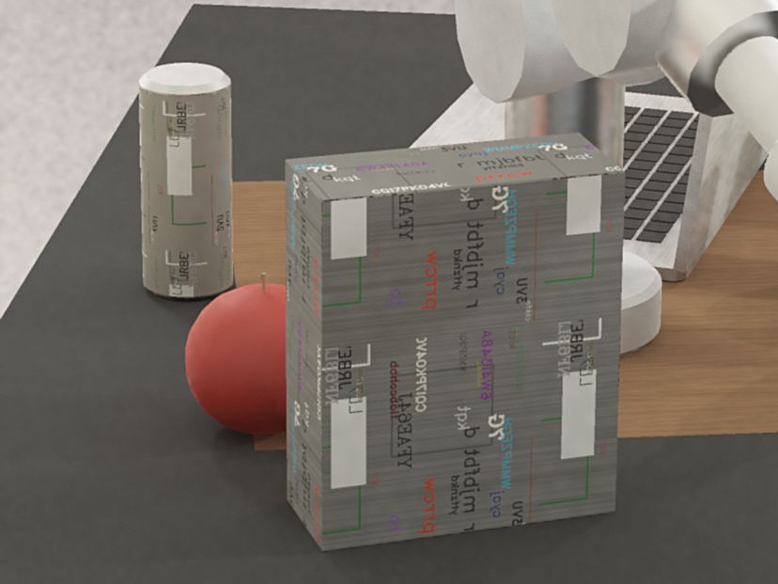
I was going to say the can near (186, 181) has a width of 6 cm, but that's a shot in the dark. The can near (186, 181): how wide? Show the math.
Distance from the camera ≈ 193.5 cm
Endpoints: (141, 183), (231, 181)
Size in the image = sqrt((231 - 141)^2 + (183 - 181)^2) = 90 px
Focal length ≈ 3300 px
Real size = distance from the camera * size in the image / focal length = 193.5 * 90 / 3300 = 5.3 cm
